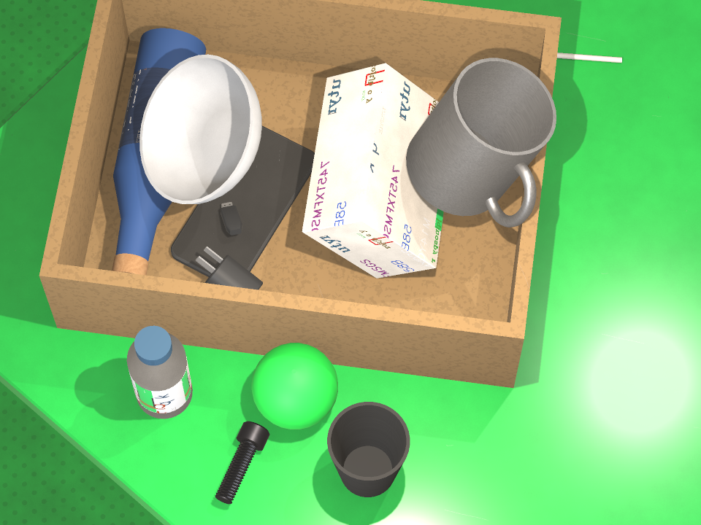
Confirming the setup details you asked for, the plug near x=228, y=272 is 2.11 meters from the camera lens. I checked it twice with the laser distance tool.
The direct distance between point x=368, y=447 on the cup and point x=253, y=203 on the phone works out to 0.28 meters.
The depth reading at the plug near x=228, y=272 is 2.11 meters.
